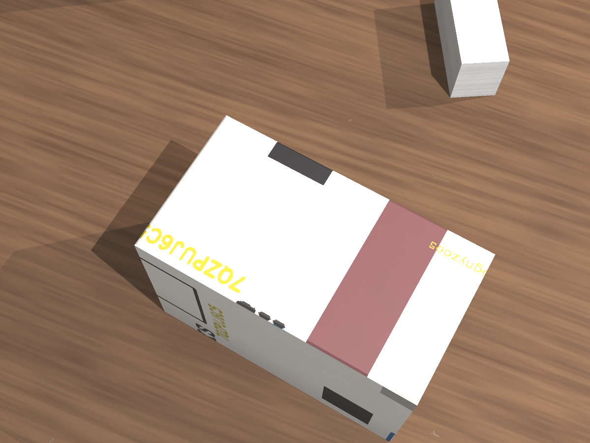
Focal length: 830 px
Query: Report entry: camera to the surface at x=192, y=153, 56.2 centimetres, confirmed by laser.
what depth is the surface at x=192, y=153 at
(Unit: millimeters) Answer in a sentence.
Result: The depth of the surface at x=192, y=153 is 562 mm.
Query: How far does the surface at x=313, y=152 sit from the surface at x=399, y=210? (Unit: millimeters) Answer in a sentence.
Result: A straight line from the surface at x=399, y=210 to the surface at x=313, y=152 would be 153 mm long.
